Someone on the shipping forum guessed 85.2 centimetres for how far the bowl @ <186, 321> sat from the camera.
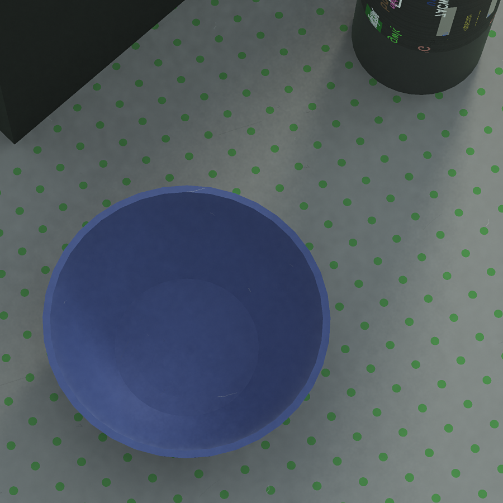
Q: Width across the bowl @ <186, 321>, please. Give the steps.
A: Depth ≈ 64.6 cm
Endpoints: (47, 356), (324, 287)
Size in the image = √((324 − 47)² + (356 − 287)²) = 285 px
Focal length ≈ 1620 px
True size = depth × size in the image / focal length = 64.6 × 285 / 1620 = 11.4 cm
